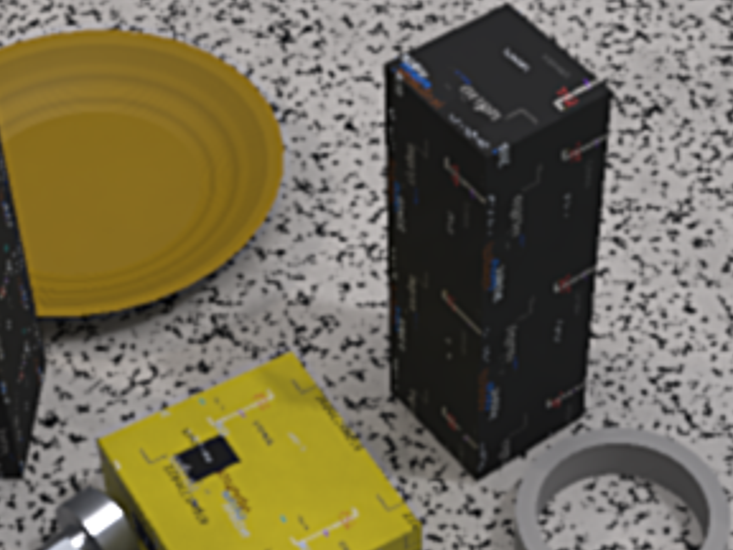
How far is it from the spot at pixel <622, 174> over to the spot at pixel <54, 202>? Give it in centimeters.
29.2 cm
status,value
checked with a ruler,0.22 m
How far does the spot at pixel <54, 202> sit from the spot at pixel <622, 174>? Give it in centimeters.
22 cm
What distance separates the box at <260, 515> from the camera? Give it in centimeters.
67.2 cm
